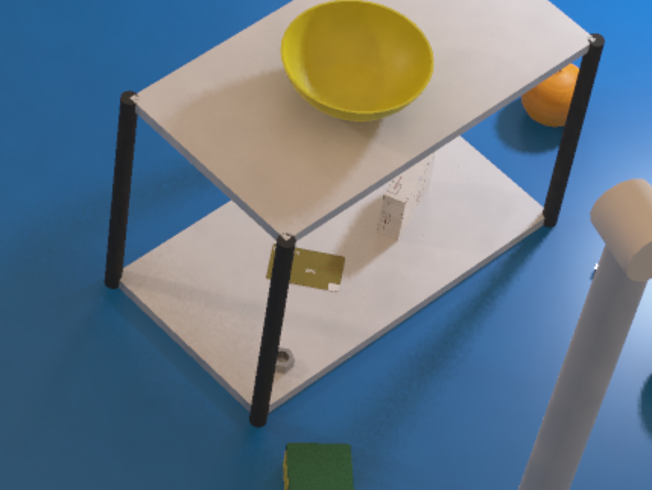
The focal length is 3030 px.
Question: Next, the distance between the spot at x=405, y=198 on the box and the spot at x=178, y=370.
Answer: 0.34m.

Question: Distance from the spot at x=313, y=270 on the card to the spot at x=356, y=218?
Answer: 0.1m.

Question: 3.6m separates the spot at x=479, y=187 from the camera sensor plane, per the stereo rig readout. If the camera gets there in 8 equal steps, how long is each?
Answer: 0.45m.

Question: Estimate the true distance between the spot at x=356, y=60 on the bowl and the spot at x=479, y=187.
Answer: 0.37m.

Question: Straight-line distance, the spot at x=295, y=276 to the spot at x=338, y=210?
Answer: 0.33m.

